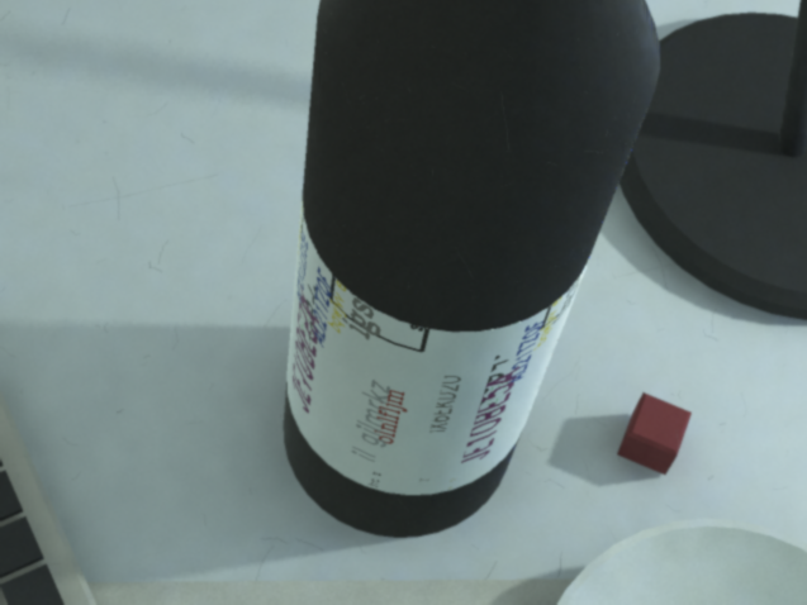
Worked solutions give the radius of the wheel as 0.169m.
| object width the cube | 0.021m |
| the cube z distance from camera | 0.56m |
